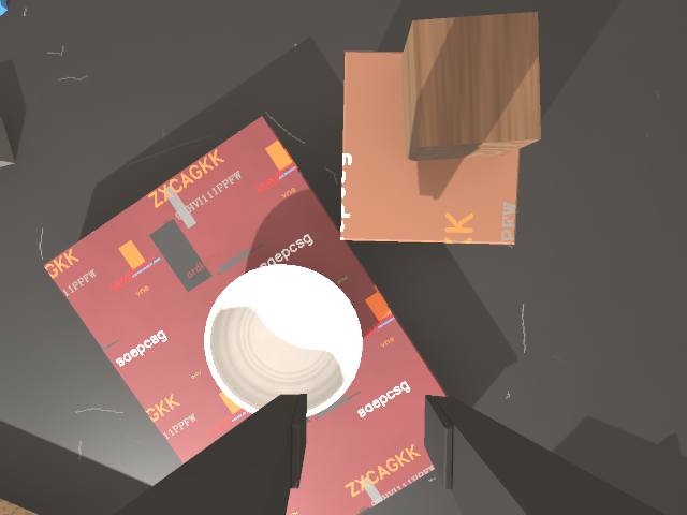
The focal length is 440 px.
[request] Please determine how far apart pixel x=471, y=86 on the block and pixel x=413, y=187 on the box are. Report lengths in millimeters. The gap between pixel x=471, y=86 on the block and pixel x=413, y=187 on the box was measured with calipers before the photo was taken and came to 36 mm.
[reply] 36 mm
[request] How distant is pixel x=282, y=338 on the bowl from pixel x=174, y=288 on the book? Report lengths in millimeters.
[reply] 52 mm
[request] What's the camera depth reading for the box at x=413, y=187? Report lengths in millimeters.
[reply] 137 mm
